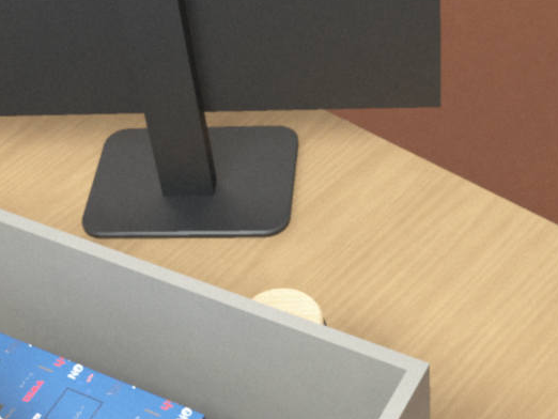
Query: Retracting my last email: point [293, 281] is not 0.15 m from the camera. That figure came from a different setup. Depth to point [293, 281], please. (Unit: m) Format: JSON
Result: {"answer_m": 1.12}
